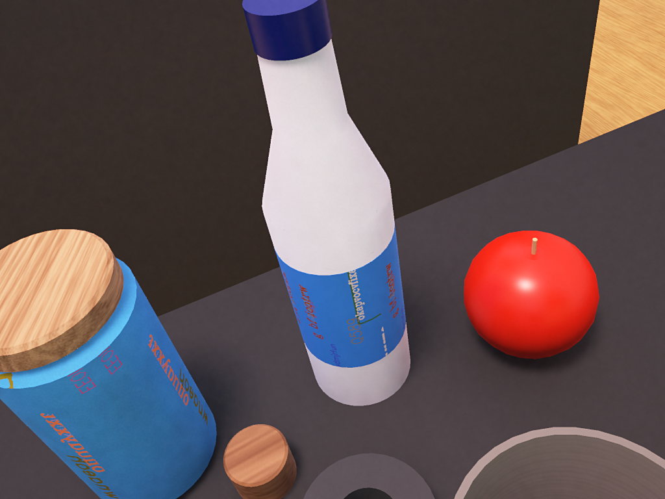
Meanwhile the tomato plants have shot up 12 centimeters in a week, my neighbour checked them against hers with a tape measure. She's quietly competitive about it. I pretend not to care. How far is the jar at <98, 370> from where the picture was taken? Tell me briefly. Estimated at 25.5 centimeters.
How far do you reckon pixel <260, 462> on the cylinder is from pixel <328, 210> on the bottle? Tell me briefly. About 14.4 centimeters apart.
